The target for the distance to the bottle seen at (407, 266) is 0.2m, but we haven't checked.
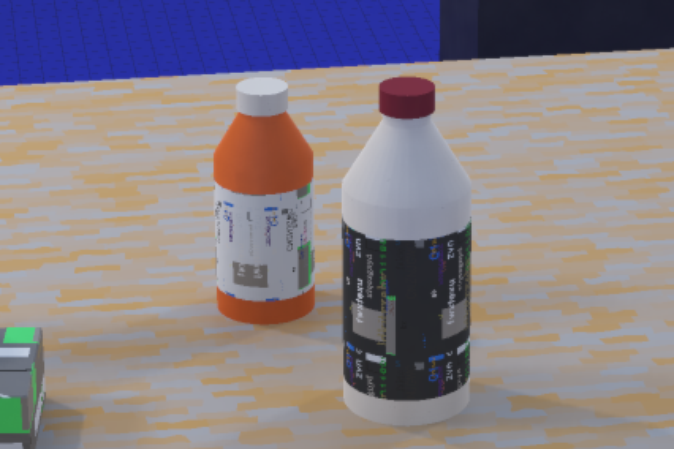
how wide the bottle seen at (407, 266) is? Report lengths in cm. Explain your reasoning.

Distance from the camera ≈ 150.6 cm
Edges: (342, 250), (470, 250)
Size in pixels = 470 − 342 = 128 px
Focal length ≈ 2810 px
True size = distance from the camera × size in pixels / focal length = 150.6 × 128 / 2810 = 6.9 cm
